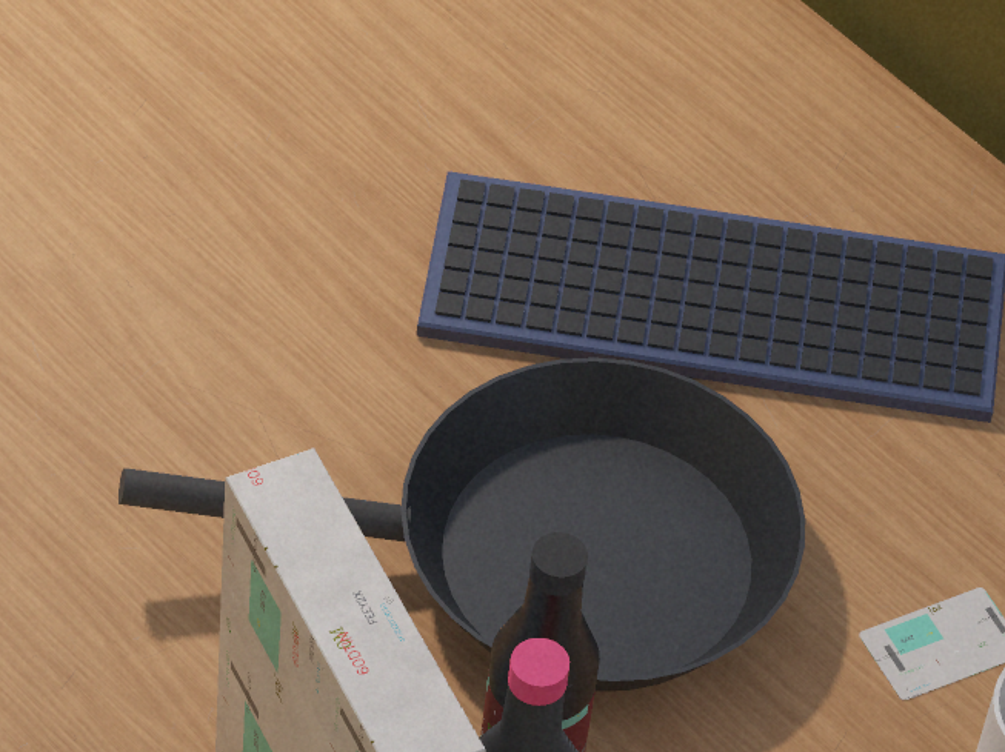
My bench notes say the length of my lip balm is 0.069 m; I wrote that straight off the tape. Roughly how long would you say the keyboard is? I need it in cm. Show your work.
Depth ≈ 269.7 cm
Endpoints: (431, 253), (999, 338)
Apparent size = √((999 - 431)² + (338 - 253)²) = 574 px
Focal length ≈ 4320 px
Real size = depth · apparent size / focal length = 269.7 · 574 / 4320 = 35.8 cm
